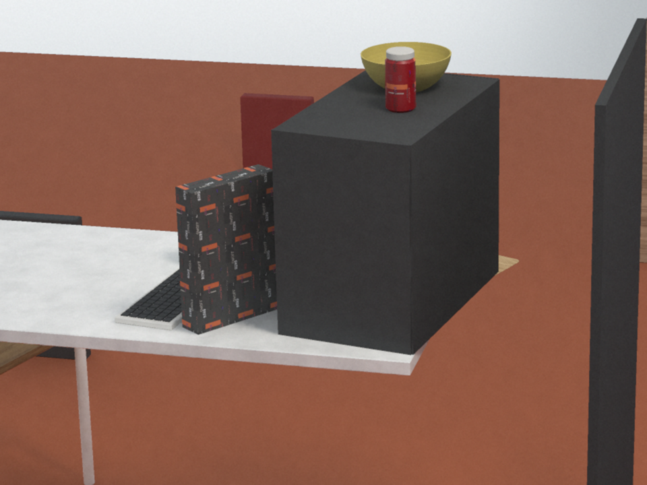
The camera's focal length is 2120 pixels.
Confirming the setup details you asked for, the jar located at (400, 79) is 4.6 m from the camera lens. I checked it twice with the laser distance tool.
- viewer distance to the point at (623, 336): 4.82 m
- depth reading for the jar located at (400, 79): 4.6 m
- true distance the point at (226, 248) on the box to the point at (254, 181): 0.16 m
